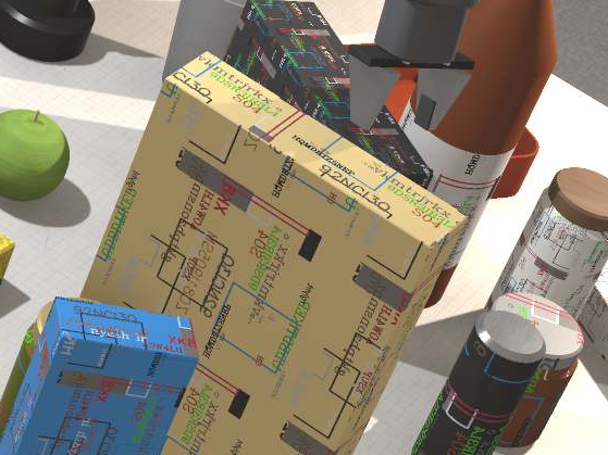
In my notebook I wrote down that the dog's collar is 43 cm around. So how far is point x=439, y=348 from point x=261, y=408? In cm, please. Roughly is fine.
About 34 cm
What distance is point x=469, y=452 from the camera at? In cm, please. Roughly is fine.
About 195 cm
